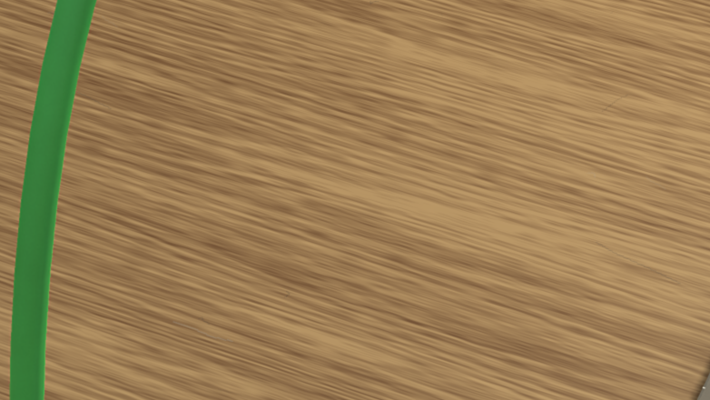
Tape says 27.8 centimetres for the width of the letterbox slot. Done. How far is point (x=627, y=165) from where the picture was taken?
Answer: 100.1 centimetres
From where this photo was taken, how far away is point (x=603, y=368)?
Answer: 92.2 centimetres
